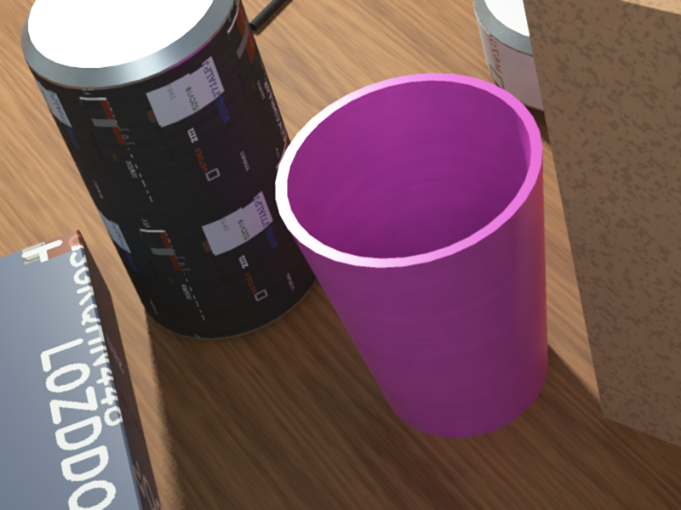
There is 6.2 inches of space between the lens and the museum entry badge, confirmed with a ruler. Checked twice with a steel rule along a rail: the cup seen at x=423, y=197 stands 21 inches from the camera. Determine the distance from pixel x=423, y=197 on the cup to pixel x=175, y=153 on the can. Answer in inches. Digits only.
3.1
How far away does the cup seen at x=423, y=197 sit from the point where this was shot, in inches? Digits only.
21
